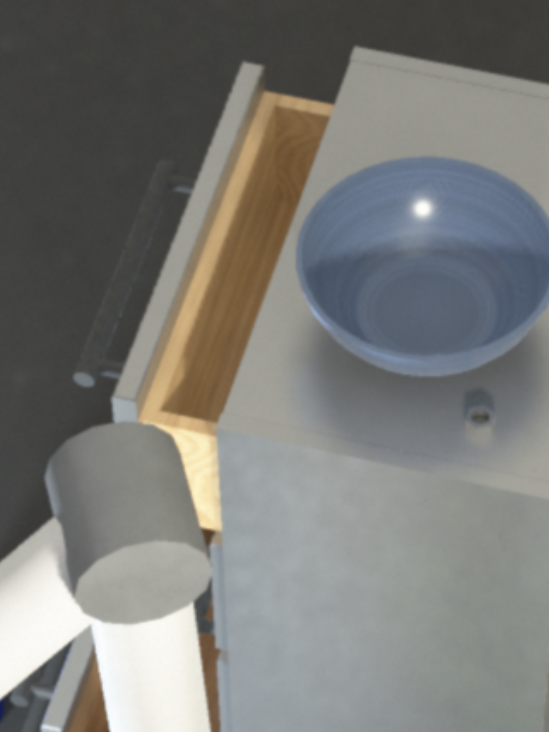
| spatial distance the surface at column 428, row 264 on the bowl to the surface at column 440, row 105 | 0.11 m |
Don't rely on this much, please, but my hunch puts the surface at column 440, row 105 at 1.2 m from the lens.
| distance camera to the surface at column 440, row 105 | 1.75 m |
